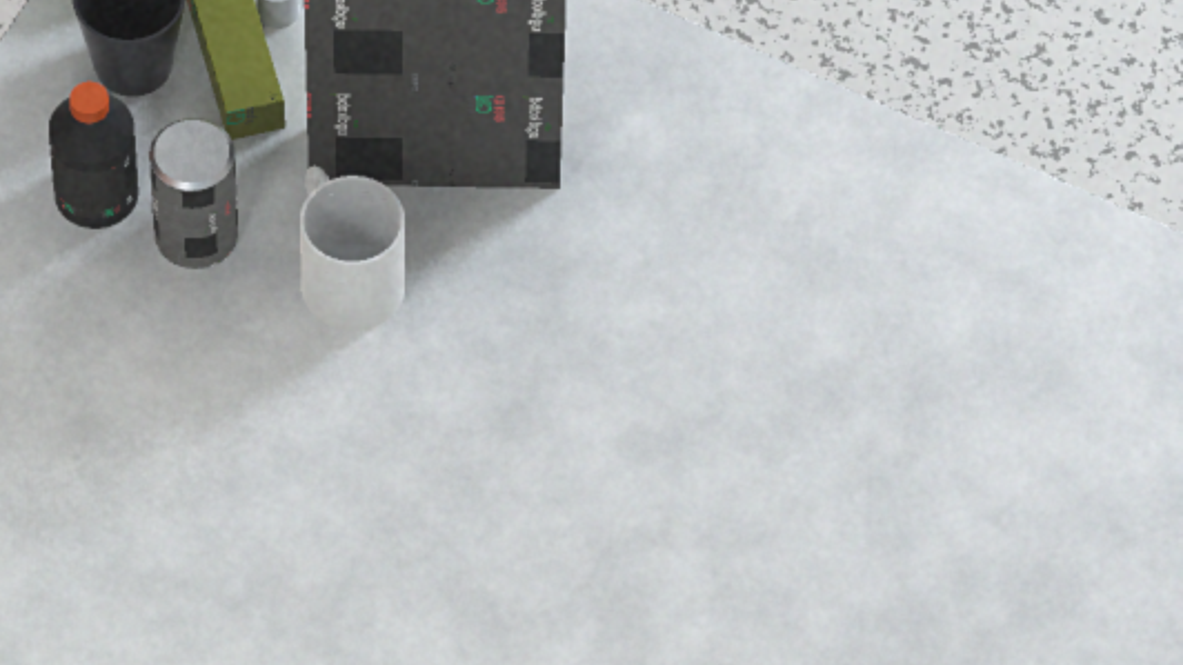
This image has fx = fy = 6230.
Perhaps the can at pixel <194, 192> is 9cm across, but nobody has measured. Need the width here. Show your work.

Depth ~ 480.1 cm
Edges: (151, 195), (235, 191)
Size in pixels = sqrt((235 - 151)**2 + (195 - 191)**2) = 84 px
True size = depth * size in pixels / focal length = 480.1 * 84 / 6230 = 6.5 cm
